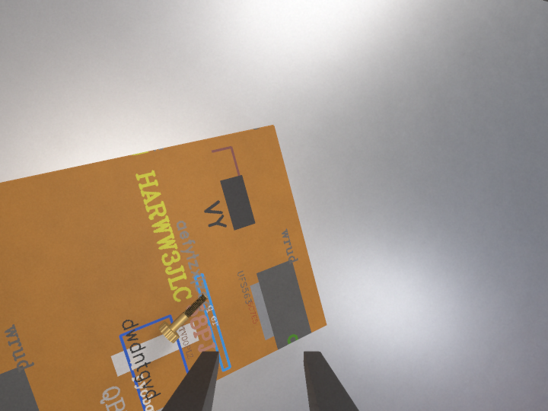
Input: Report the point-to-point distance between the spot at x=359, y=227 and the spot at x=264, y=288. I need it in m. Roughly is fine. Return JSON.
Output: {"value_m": 0.11}
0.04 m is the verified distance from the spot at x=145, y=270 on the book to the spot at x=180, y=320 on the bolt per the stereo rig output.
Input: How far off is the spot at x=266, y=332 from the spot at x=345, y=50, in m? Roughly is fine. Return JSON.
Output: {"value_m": 0.26}
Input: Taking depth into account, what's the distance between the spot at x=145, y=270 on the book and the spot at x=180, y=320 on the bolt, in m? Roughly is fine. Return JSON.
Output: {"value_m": 0.04}
